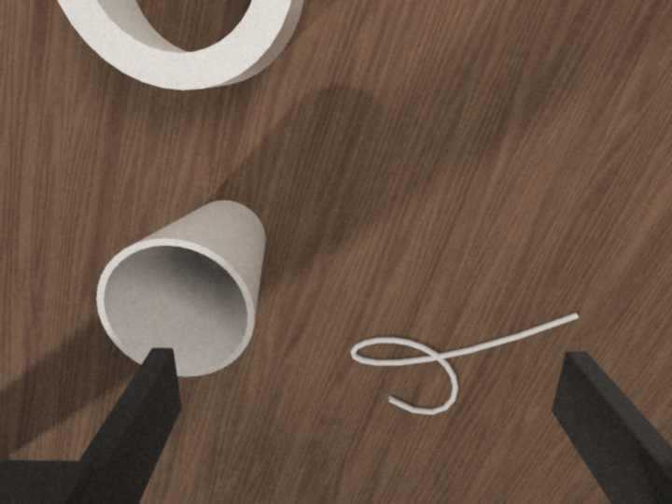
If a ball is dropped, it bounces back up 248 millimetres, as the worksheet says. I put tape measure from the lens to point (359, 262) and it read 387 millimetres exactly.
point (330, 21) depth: 318 millimetres.
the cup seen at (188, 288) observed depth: 346 millimetres.
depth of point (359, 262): 387 millimetres.
